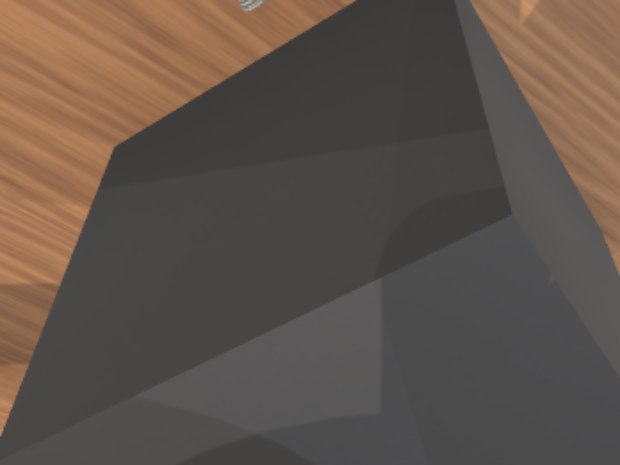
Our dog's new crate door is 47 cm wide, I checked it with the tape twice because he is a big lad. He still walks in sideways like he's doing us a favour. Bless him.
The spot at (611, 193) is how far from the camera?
Approximately 13.8 cm.
